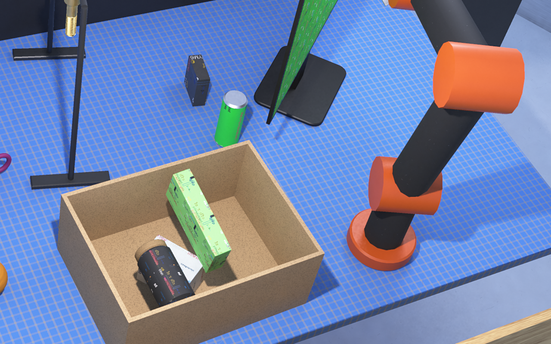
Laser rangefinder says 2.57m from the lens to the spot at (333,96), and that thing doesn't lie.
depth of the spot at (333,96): 2.57m
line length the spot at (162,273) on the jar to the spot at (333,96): 0.75m
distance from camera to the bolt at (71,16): 2.04m
